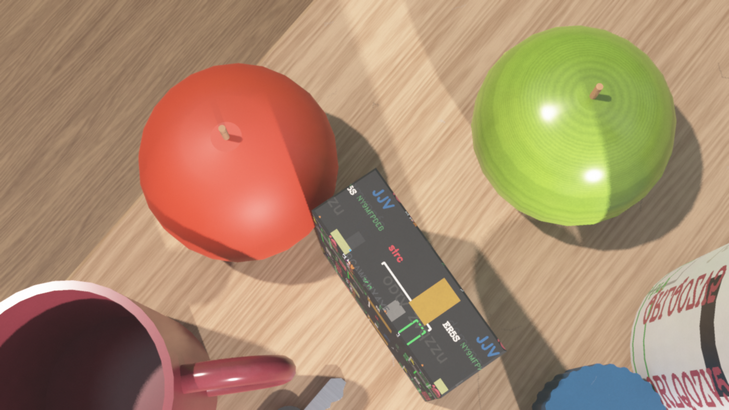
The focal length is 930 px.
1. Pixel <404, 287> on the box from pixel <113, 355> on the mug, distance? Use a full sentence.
Pixel <404, 287> on the box and pixel <113, 355> on the mug are 146 millimetres apart.
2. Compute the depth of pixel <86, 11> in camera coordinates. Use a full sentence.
Measured from the camera, pixel <86, 11> is 1084 millimetres away.
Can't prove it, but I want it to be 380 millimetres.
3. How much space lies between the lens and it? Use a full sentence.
Pixel <86, 11> has a depth from the camera of 1084 millimetres.
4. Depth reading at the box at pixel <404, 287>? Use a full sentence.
Measured from the camera, the box at pixel <404, 287> is 309 millimetres away.
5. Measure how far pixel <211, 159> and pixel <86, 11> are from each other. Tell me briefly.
Straight-line distance, pixel <211, 159> to pixel <86, 11>: 821 millimetres.
